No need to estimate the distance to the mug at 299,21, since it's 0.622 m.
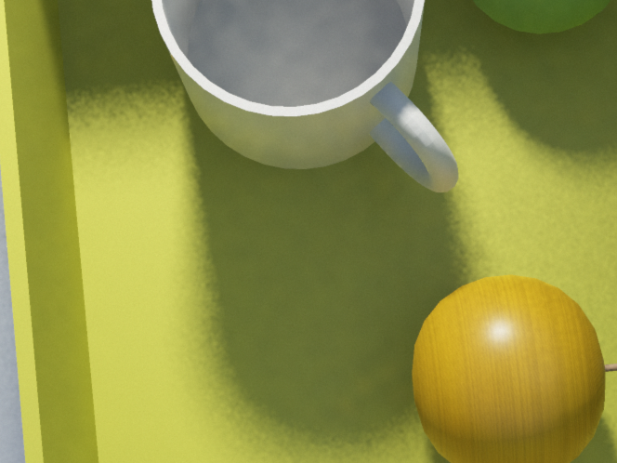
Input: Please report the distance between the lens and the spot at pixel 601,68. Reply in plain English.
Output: Seen from the camera, the spot at pixel 601,68 lies at a depth of 0.62 m.
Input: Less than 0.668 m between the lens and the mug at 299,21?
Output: Yes
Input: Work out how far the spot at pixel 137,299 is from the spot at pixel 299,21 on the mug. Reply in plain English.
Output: The direct distance between the spot at pixel 299,21 on the mug and the spot at pixel 137,299 works out to 0.107 m.
